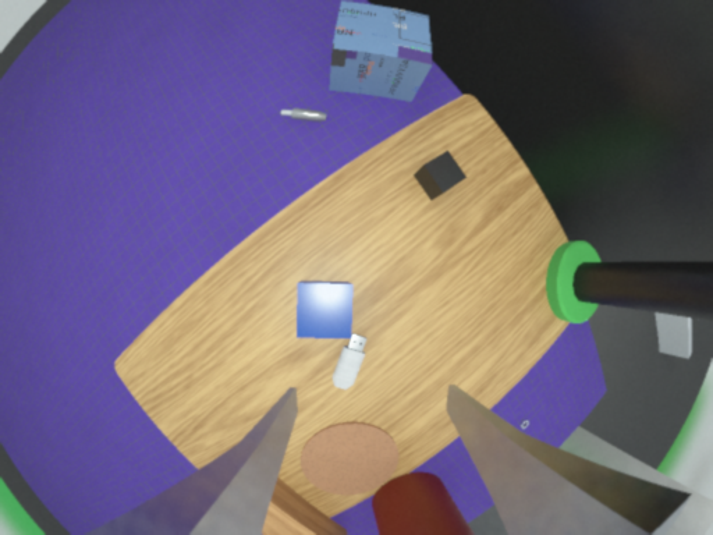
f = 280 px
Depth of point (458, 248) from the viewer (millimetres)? 237 millimeters
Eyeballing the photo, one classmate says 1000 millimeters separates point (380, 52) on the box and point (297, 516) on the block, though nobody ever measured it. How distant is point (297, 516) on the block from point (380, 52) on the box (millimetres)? 400 millimeters
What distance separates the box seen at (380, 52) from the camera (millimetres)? 169 millimeters
